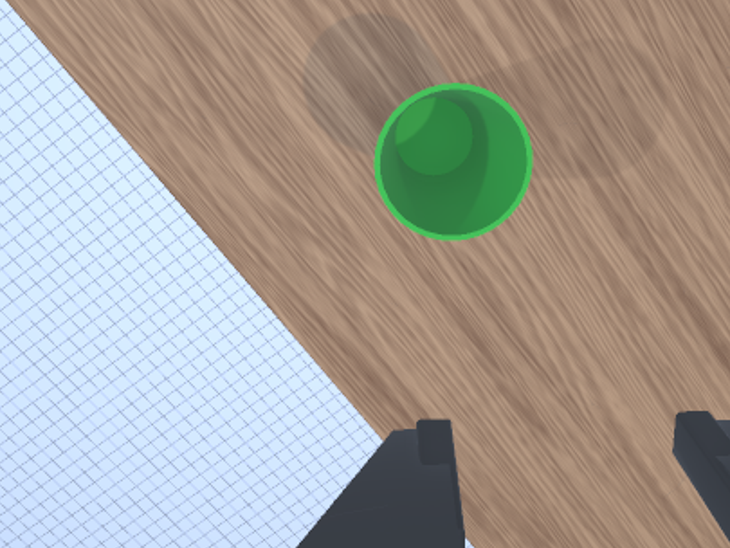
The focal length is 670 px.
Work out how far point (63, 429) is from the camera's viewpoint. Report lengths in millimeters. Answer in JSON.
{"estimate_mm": 1511}
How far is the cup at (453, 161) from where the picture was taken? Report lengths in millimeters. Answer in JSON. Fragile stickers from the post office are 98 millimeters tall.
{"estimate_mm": 444}
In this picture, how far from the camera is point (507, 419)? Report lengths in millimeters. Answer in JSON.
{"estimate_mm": 513}
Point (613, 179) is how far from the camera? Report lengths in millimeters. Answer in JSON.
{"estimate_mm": 452}
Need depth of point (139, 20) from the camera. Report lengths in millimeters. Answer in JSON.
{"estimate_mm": 419}
